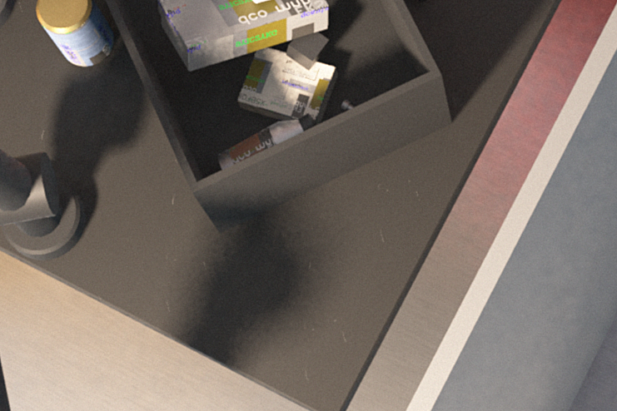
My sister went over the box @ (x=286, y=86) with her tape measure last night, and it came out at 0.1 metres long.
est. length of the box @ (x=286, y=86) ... 0.1 metres.
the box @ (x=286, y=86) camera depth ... 2.29 metres.
